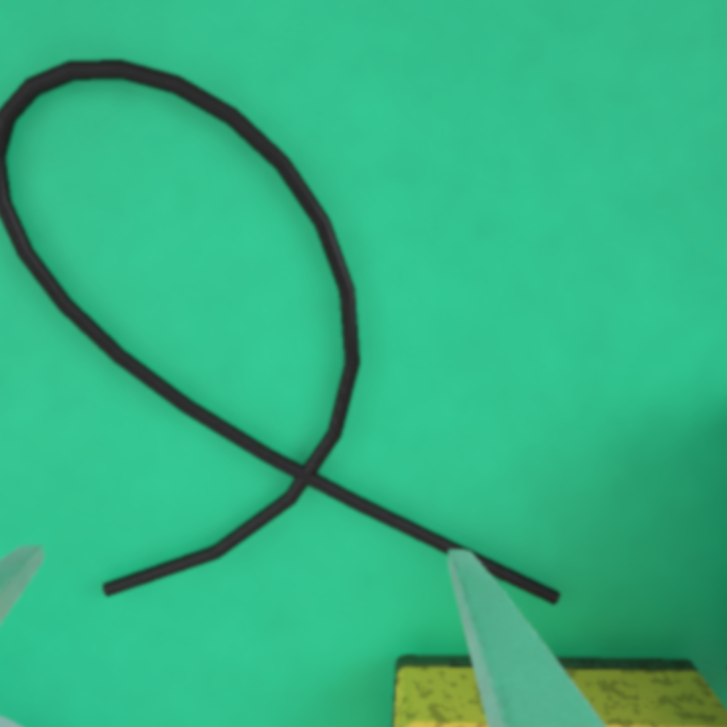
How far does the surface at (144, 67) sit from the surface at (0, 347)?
About 95 mm.
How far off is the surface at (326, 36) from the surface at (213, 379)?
About 104 mm, straight-line.
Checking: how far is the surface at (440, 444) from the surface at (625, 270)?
Approximately 78 mm.
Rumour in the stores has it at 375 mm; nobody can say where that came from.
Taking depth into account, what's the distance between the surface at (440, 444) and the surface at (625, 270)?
I'd say 78 mm.
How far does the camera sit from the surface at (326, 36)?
Roughly 213 mm from the viewpoint.
